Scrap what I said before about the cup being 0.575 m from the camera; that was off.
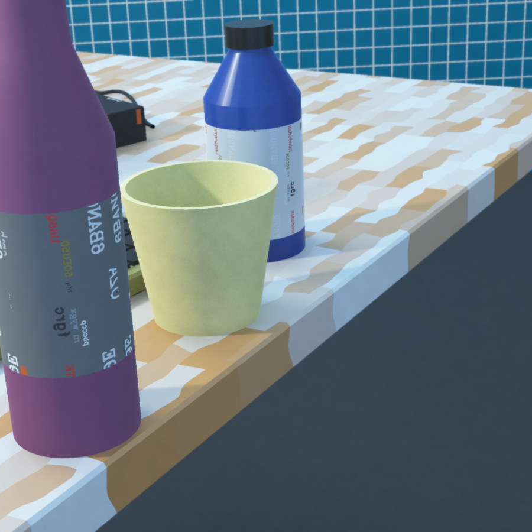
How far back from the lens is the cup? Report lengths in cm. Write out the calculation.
Actual size ~ 7.1 cm
Edge pixels: (135, 248), (268, 248)
Size in pixels = 268 - 135 = 133 px
Focal length ~ 1110 px
Depth = focal length * actual size / size in pixels = 1110 * 7.1 / 133 = 59.3 cm
